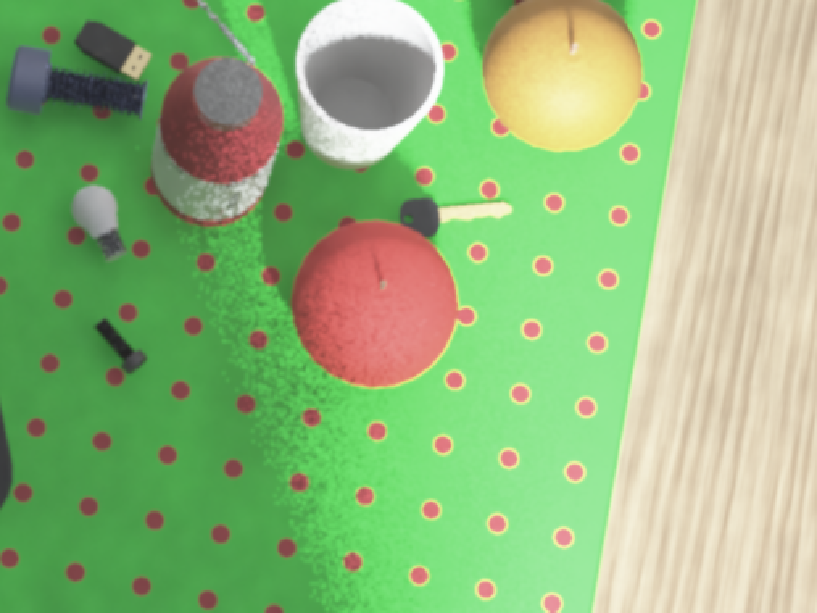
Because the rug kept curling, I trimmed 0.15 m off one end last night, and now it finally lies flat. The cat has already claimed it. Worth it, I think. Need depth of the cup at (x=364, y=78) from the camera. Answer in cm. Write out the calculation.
Real span ≈ 7.5 cm
Edges: (303, 133), (419, 17)
Apparent span = √((419 − 303)² + (133 − 17)²) = 164 px
Focal length ≈ 4430 px
Depth = focal length × real span / apparent span = 4430 × 7.5 / 164 = 202.6 cm
